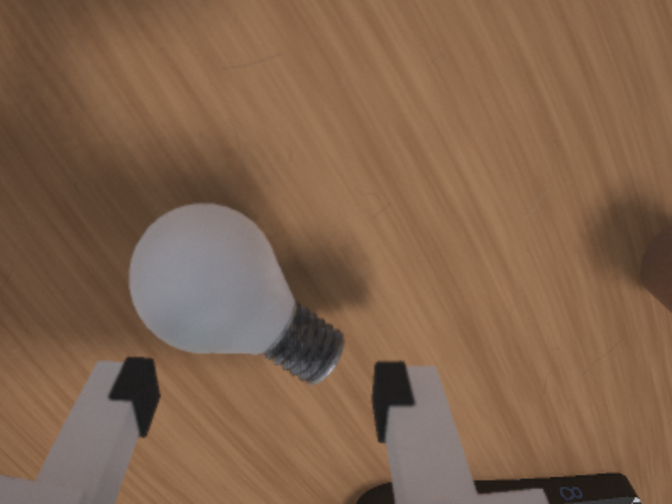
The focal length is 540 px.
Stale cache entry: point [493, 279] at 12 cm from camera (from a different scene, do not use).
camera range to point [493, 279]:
15.4 cm
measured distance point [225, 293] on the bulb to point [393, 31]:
7.4 cm
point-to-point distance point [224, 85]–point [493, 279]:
9.3 cm
